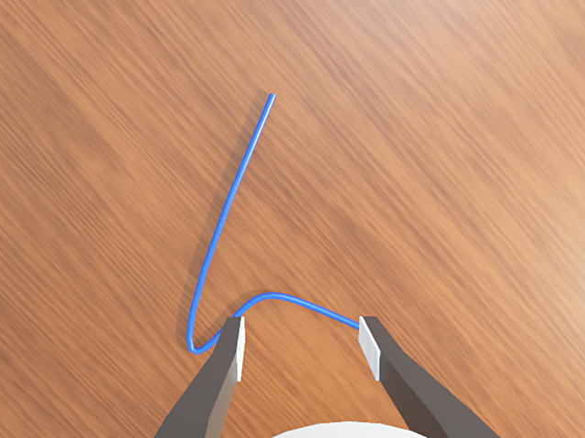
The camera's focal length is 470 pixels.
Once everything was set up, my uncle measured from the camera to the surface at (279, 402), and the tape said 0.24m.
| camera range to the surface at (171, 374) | 0.237m |
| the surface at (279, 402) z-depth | 0.24m |
